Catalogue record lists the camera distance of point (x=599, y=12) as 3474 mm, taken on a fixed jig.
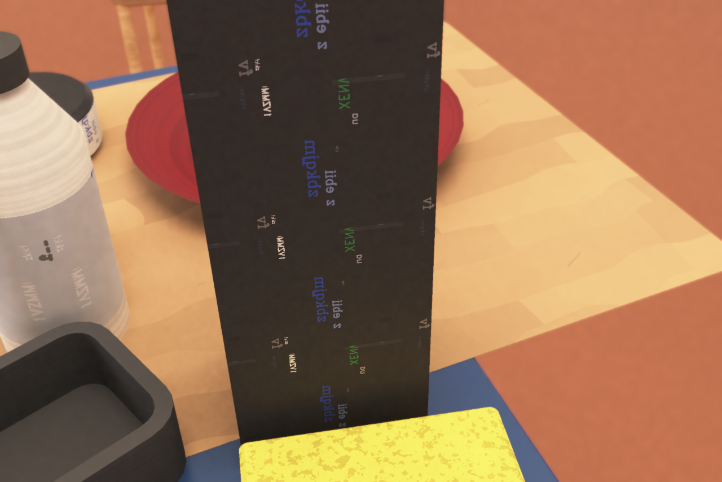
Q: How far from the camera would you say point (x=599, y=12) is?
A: 3474 mm.
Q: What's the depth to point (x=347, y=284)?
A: 369 mm.
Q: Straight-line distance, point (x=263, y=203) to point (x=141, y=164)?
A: 291 mm.
